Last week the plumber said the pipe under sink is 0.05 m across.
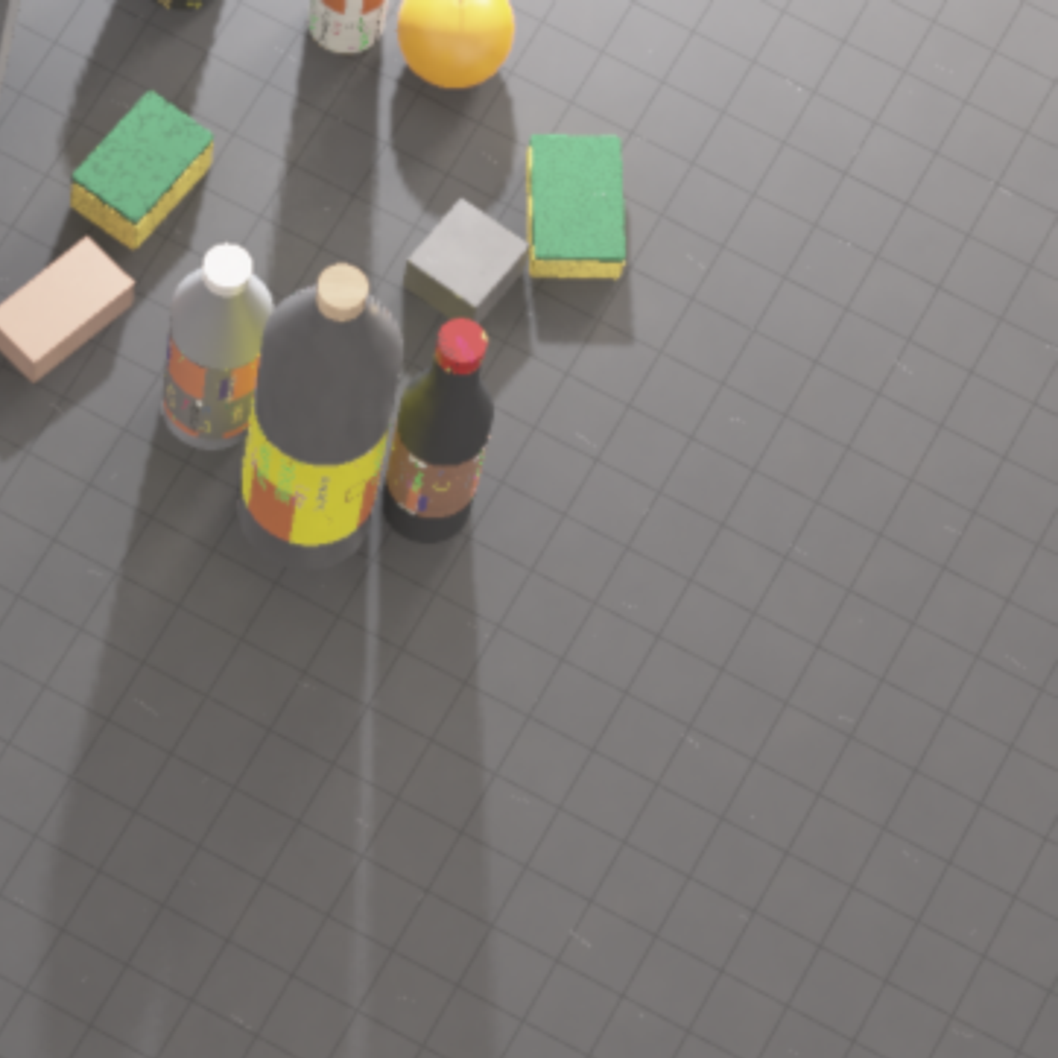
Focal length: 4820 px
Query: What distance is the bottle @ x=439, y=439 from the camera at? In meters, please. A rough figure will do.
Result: 3
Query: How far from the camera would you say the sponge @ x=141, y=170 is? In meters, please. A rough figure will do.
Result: 3.2
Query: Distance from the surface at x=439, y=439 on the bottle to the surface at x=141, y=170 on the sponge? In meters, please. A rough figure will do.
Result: 0.3
